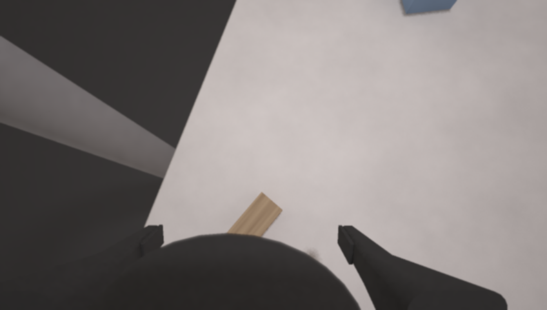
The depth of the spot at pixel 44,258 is 1047 millimetres.
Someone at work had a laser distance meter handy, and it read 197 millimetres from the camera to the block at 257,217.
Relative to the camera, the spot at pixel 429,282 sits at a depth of 77 millimetres.
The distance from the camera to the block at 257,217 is 197 millimetres.
